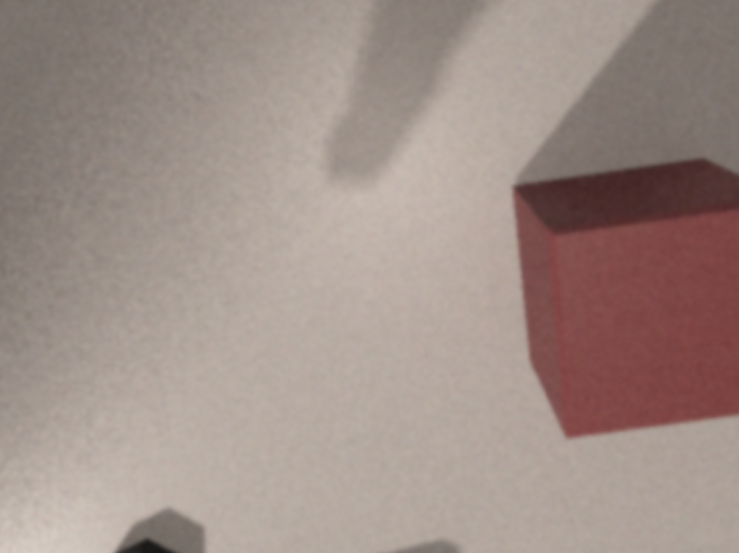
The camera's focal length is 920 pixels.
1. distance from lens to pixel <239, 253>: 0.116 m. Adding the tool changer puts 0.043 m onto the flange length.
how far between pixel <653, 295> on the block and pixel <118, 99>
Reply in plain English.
Straight line: 0.066 m.
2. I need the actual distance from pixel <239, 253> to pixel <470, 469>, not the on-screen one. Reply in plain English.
Straight line: 0.043 m.
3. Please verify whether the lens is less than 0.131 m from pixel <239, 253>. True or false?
True
